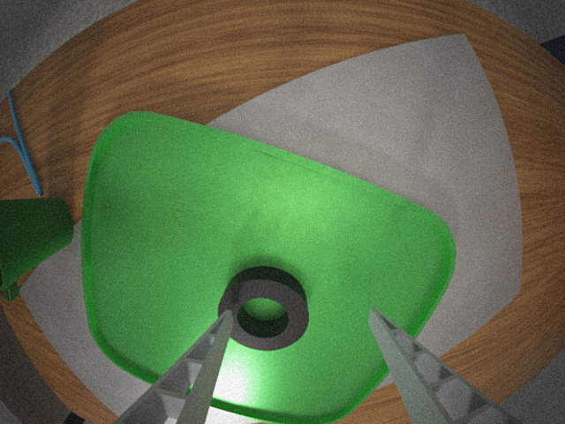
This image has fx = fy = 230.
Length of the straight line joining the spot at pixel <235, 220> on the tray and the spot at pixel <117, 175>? 9.4 cm
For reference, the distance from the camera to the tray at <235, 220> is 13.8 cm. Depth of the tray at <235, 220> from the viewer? 13.8 cm
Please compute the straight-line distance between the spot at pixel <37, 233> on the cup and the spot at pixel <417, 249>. 27.8 cm
